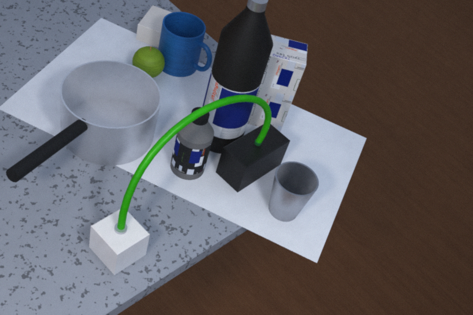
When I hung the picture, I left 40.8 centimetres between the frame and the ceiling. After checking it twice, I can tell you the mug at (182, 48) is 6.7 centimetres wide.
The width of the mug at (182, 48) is 6.7 centimetres.
